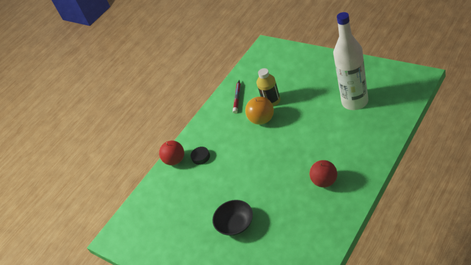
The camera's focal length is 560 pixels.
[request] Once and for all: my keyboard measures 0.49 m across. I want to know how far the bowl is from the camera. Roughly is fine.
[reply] Looks like 1.4 m.
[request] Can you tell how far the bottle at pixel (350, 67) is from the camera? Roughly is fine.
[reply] 1.5 m, roughly.
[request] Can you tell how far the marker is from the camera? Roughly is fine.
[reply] Depth: 1.7 m.
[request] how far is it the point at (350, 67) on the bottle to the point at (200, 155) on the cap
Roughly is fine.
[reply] Just about 0.5 m.
